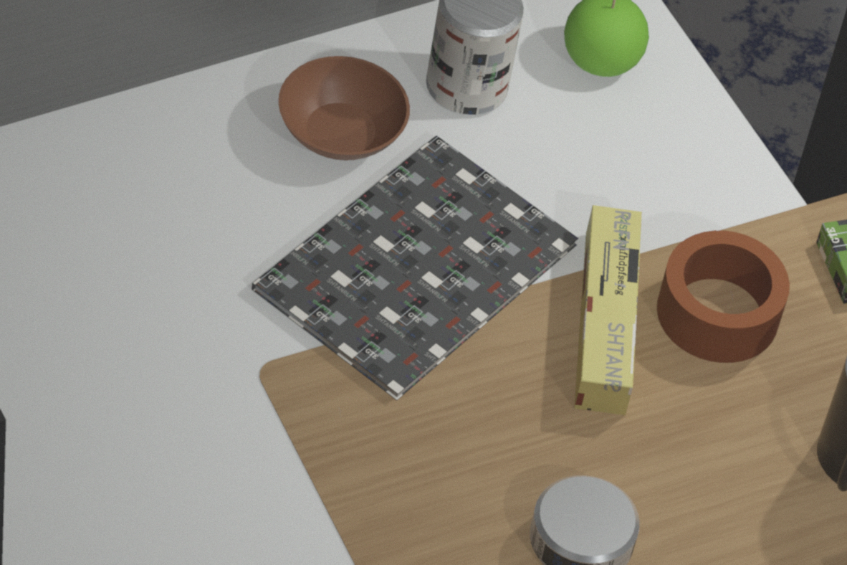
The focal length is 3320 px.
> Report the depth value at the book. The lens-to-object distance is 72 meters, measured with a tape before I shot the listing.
I think there's been a mix-up: it looks like 2.82 meters, not 72 meters.
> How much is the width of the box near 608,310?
Approximately 0.05 meters.
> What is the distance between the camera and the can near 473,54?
Depth: 2.88 meters.
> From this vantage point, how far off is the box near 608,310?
About 2.78 meters from the camera.
